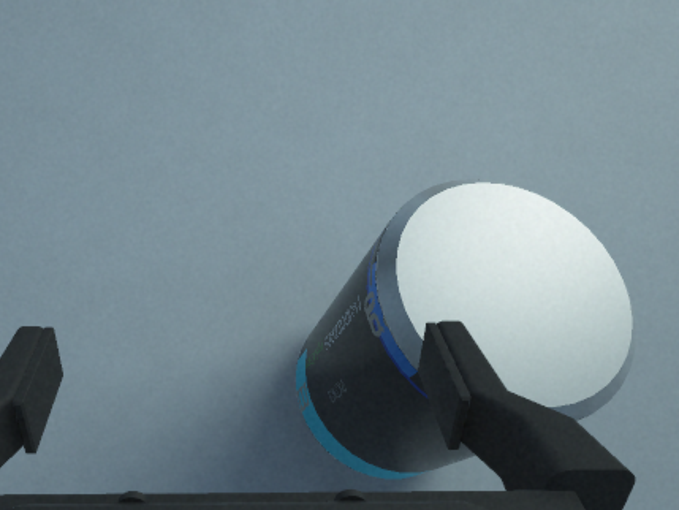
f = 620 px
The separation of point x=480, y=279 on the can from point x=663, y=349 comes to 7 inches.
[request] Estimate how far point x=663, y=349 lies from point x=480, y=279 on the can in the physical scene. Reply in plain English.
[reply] It comes to 7 inches.
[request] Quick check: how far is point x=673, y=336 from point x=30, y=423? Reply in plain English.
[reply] 11 inches
